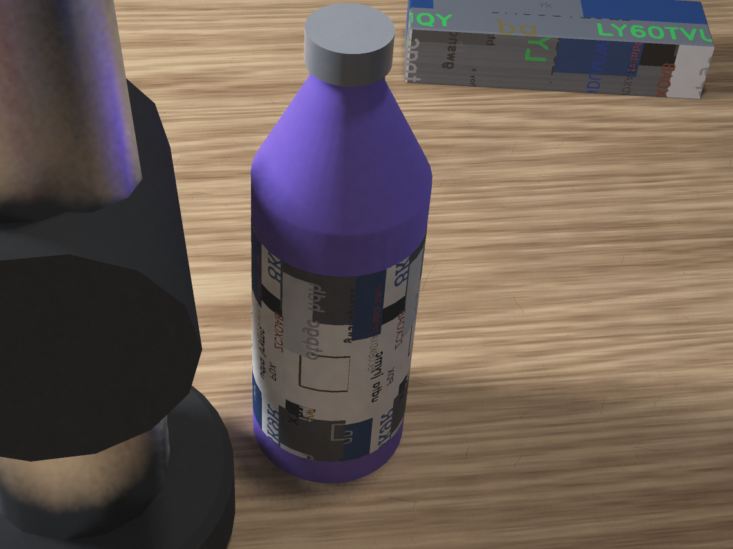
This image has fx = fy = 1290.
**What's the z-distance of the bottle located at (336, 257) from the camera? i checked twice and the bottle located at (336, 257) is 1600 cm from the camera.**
It looks closer to 45.6 cm, so I'd double-check that 1600 cm.

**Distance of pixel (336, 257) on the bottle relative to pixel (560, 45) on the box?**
approx. 33 cm

